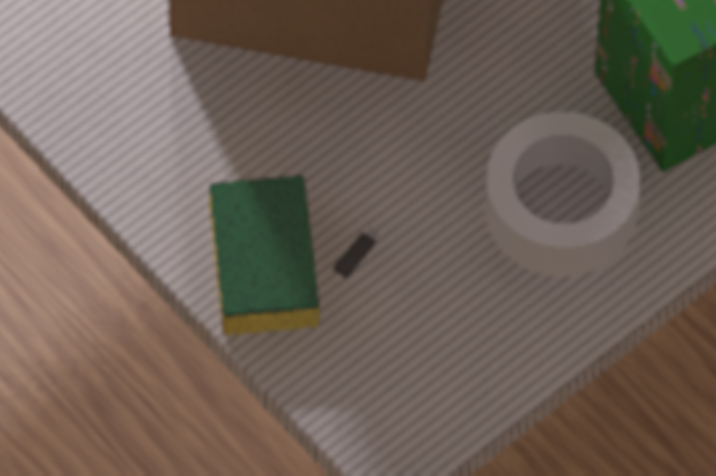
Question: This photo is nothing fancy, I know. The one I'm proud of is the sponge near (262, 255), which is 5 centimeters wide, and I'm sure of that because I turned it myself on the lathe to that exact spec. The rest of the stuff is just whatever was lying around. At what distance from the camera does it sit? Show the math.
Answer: True size = 5.0 cm (given)
Endpoints: (214, 260), (312, 249)
Size in the image = √((312 - 214)² + (260 - 249)²) = 99 px
Focal length ≈ 7000 px
Distance = focal length · true size / size in the image = 7000 · 5.0 / 99 = 353.5 cm
